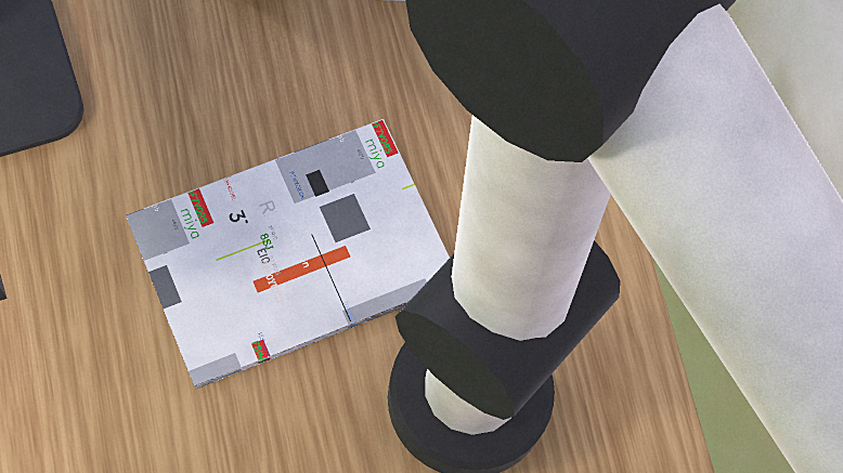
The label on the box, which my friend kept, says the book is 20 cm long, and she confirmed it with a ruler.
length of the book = 20 cm
